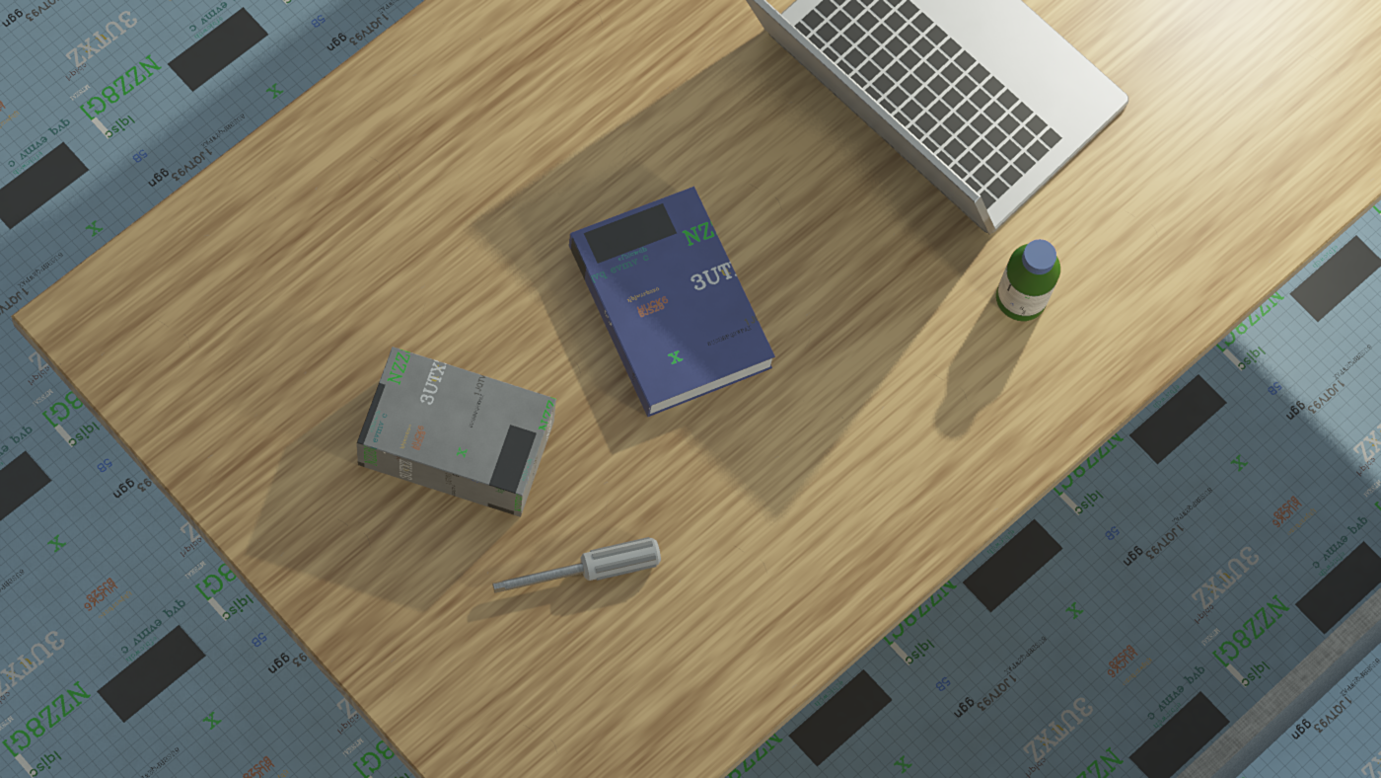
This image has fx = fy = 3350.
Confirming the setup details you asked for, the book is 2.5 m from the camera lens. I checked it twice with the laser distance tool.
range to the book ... 2.5 m.
